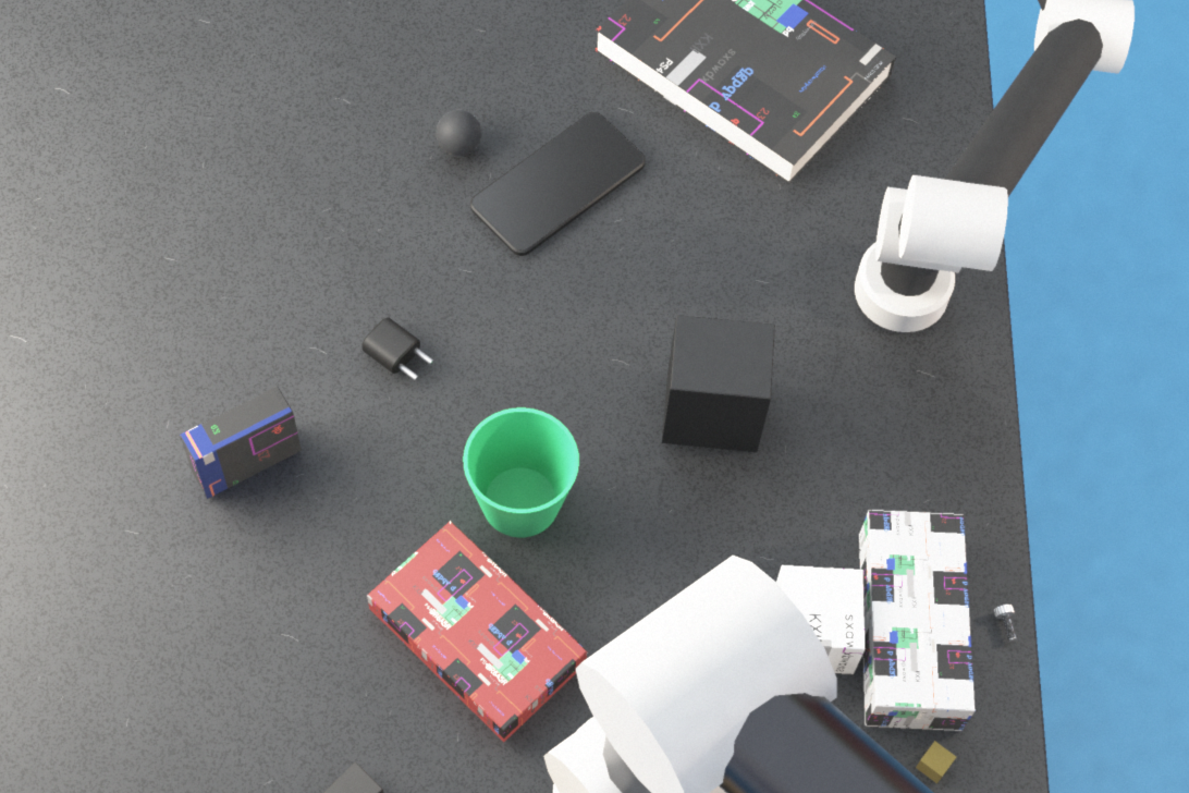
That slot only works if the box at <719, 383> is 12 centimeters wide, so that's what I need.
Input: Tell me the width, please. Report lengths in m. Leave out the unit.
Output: 0.08
